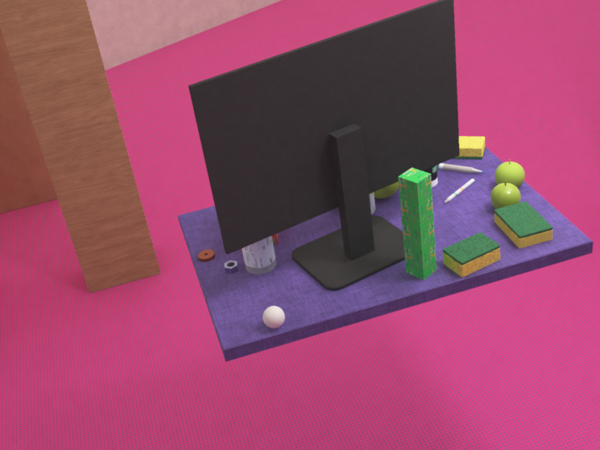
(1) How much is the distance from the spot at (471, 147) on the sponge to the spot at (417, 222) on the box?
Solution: approx. 0.48 m
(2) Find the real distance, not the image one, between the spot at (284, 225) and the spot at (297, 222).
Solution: approx. 0.03 m
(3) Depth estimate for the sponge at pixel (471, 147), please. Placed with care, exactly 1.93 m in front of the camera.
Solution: 1.93 m
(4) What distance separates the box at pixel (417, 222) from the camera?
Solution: approx. 1.52 m
